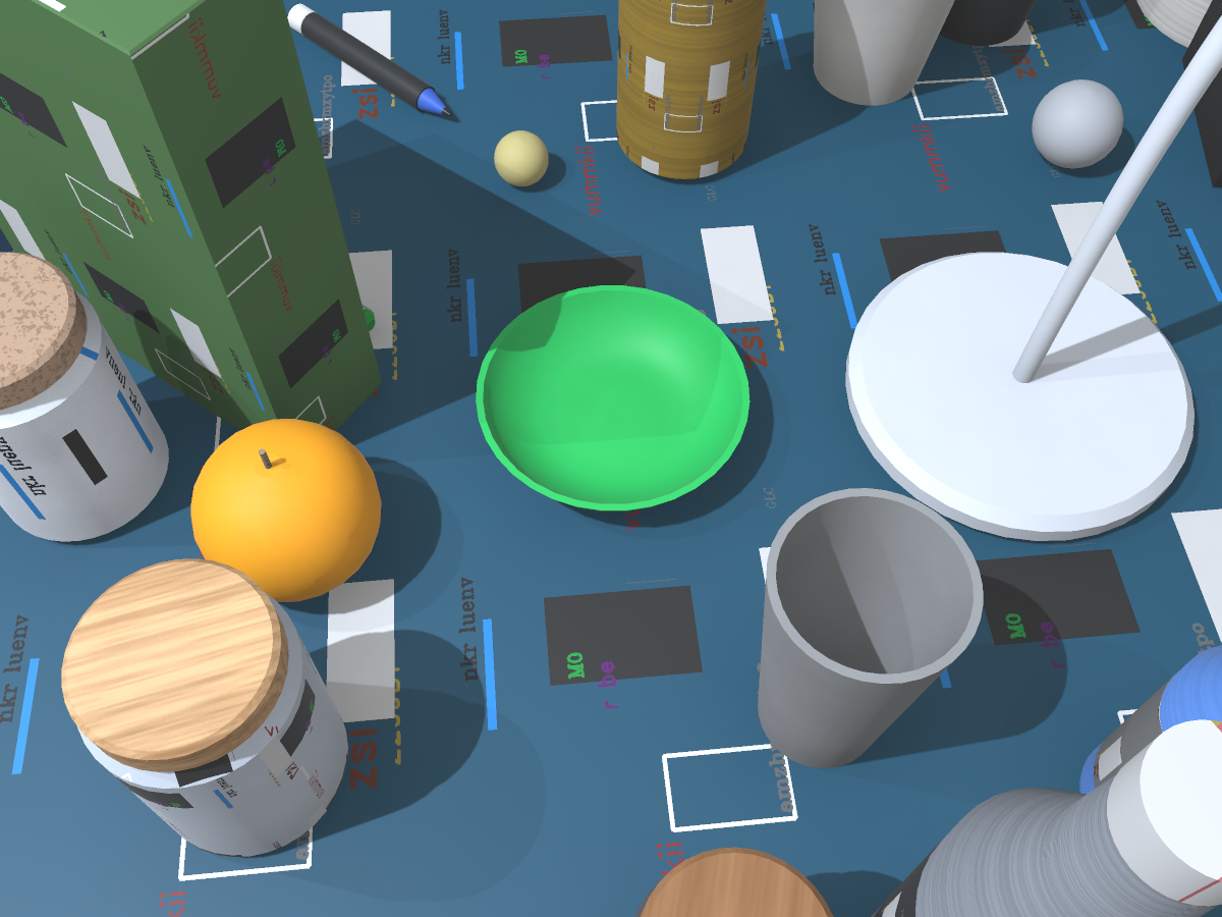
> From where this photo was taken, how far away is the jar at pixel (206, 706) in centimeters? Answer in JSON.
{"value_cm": 35.5}
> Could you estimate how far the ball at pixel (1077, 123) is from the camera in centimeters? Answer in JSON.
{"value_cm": 59}
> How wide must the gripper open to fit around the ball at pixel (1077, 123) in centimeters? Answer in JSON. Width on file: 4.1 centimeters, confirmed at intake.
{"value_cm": 4.1}
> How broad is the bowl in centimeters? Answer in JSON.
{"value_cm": 11.4}
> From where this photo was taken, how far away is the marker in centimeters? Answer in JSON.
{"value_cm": 63.6}
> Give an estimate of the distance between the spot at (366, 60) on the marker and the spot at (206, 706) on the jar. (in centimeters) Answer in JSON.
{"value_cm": 39.8}
